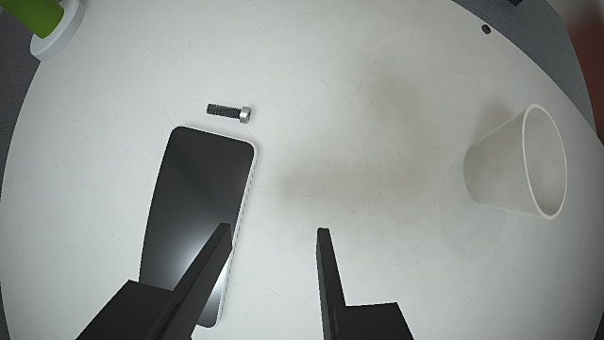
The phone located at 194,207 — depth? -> 15.2 cm
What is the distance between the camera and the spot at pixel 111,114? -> 15.9 cm
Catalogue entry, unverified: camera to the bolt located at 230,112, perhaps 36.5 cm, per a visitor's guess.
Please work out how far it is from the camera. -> 16.2 cm
